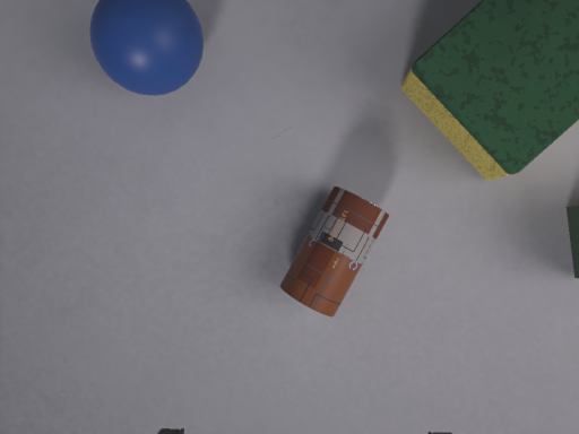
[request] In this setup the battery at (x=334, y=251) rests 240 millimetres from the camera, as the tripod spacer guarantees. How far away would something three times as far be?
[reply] 720 millimetres
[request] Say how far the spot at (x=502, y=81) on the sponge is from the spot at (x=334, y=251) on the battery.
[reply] 117 millimetres
